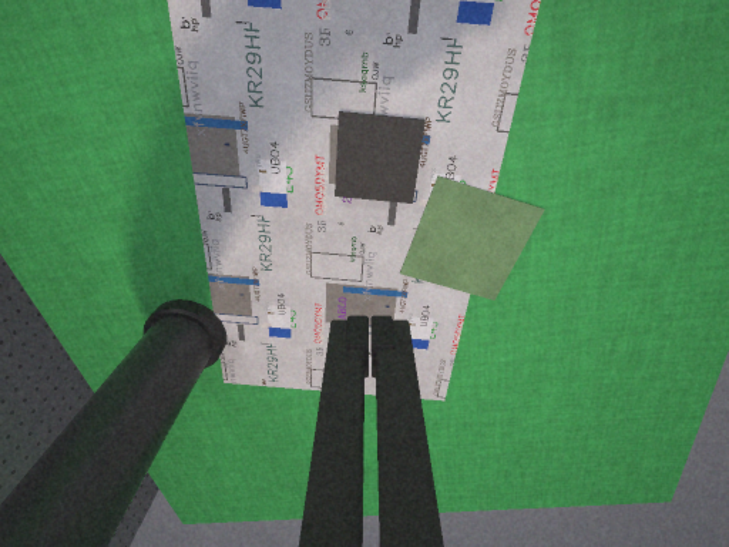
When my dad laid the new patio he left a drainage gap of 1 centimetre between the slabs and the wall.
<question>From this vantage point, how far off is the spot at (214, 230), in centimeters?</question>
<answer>39.5 centimetres</answer>
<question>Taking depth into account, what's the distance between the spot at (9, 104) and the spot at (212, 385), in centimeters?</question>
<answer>35.7 centimetres</answer>
